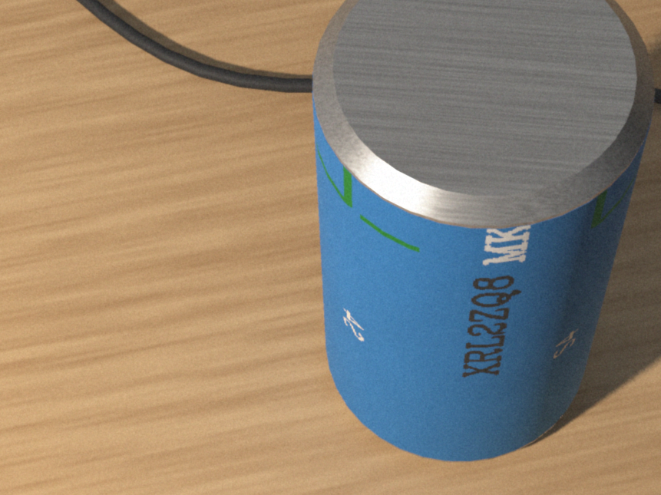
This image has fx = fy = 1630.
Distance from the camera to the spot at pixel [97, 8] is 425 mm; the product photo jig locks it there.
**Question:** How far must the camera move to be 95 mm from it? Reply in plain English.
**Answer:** That would be 330 mm.

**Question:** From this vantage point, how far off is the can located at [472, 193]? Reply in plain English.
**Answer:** The range from the camera to the can located at [472, 193] is 269 mm.

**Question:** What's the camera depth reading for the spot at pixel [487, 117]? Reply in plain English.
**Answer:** The distance between the lens and the spot at pixel [487, 117] is 277 mm.

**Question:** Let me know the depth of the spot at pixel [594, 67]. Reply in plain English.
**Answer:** The range from the camera to the spot at pixel [594, 67] is 281 mm.

